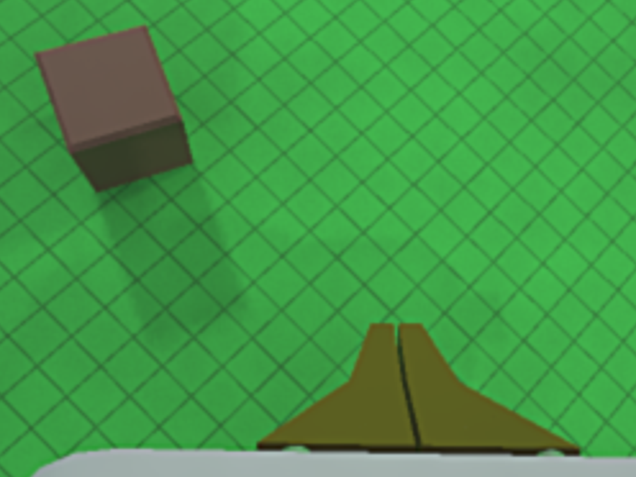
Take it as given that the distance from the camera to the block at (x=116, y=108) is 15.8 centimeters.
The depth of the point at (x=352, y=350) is 17.3 centimeters.
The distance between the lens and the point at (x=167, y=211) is 18.1 centimeters.
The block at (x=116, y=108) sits 15.8 centimeters from the camera.
